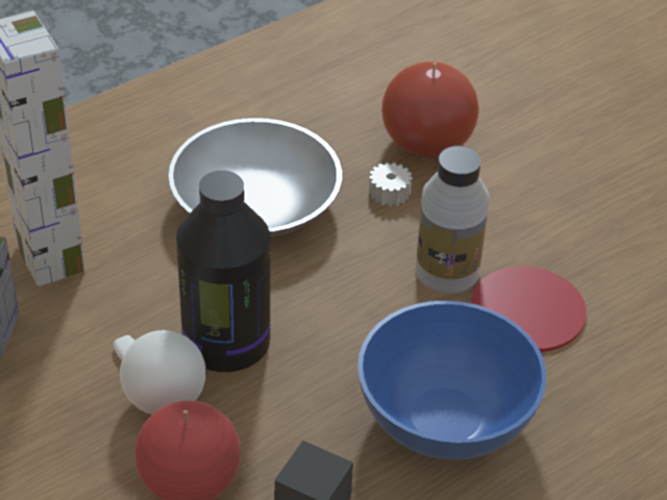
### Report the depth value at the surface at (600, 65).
1.344 m

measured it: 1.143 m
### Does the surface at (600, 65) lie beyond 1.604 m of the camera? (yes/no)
No

